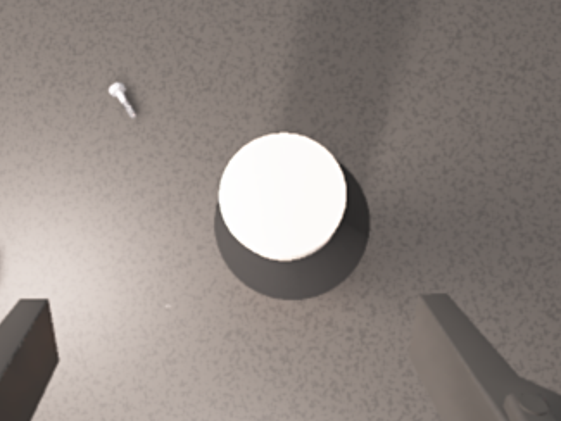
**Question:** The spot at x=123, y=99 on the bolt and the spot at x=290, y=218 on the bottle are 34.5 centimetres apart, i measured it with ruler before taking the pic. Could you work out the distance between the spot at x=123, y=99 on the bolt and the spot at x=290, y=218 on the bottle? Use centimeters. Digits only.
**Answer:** 34.5

